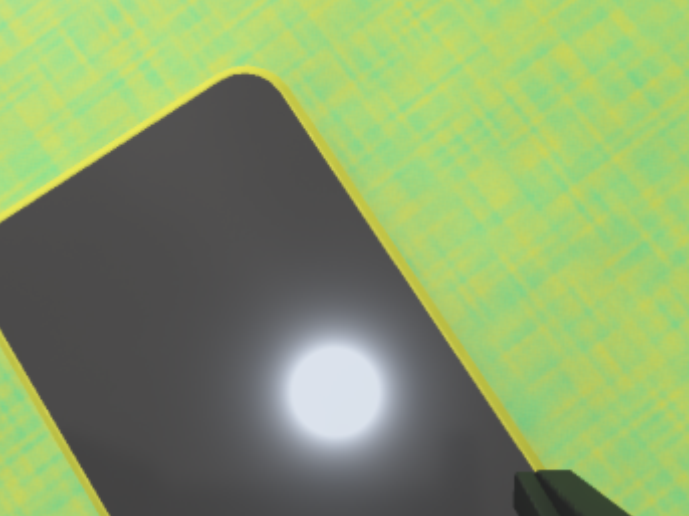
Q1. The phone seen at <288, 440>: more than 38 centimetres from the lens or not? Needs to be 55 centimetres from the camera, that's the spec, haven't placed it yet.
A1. No

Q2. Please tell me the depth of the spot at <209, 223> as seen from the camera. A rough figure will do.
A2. 16 centimetres

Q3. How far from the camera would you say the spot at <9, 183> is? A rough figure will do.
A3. 16 centimetres

